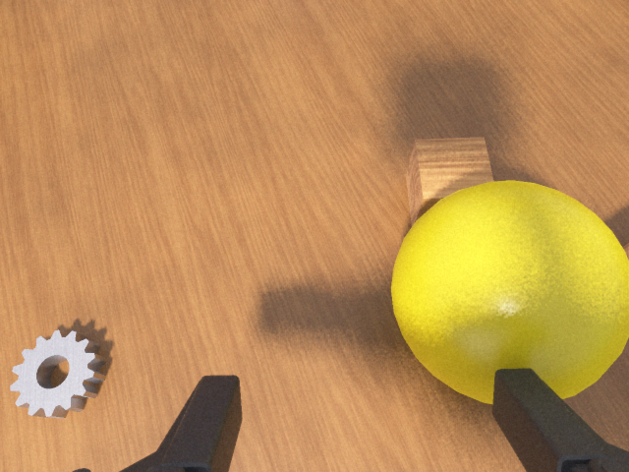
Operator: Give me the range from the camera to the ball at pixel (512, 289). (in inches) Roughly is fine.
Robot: 4 inches
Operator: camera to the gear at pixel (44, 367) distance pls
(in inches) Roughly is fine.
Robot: 7 inches
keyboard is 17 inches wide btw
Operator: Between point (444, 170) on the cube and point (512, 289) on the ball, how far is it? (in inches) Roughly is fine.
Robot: 3 inches
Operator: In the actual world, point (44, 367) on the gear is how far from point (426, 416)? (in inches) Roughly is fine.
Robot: 6 inches
